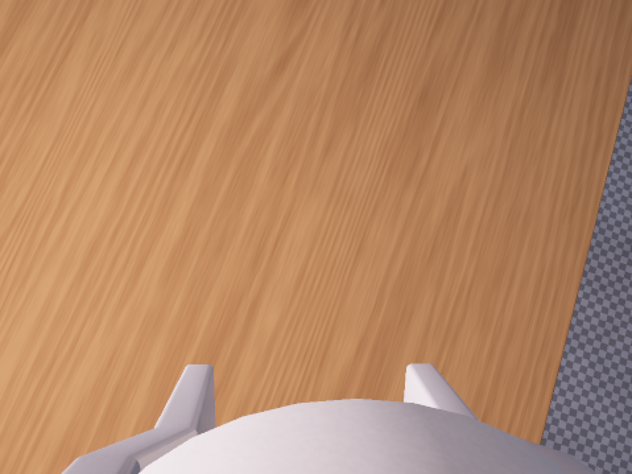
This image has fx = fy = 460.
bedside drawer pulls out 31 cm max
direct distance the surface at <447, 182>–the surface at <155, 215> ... 24 cm
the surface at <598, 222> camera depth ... 121.9 cm
